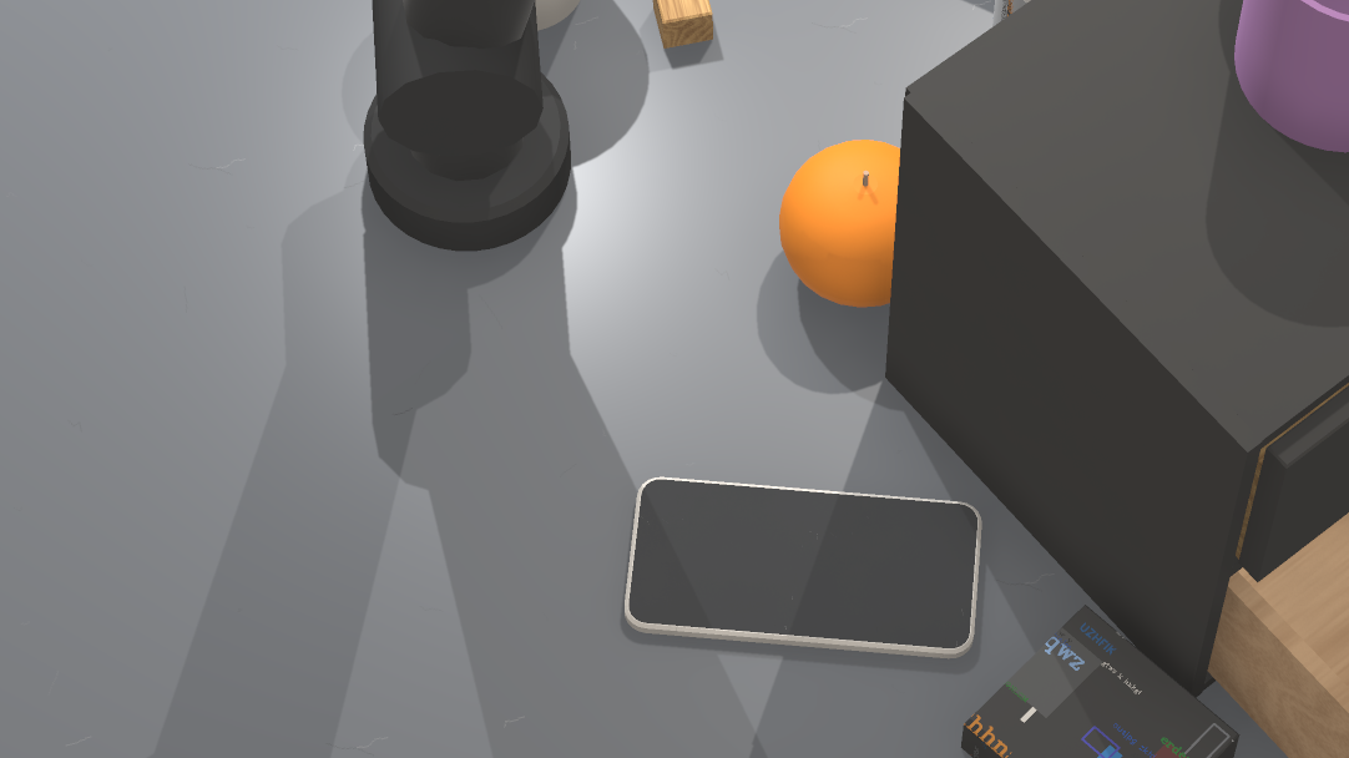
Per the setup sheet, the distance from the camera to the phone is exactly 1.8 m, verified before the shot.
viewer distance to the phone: 1.8 m
